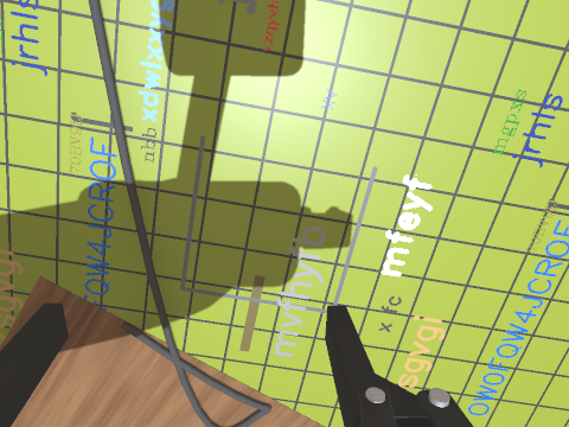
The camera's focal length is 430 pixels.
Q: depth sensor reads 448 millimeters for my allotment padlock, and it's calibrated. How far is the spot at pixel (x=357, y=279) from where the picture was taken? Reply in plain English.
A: In camera coordinates, the spot at pixel (x=357, y=279) has a depth of 254 millimeters.
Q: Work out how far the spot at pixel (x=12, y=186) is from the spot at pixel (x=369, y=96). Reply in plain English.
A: The direct distance between the spot at pixel (x=12, y=186) and the spot at pixel (x=369, y=96) works out to 191 millimeters.
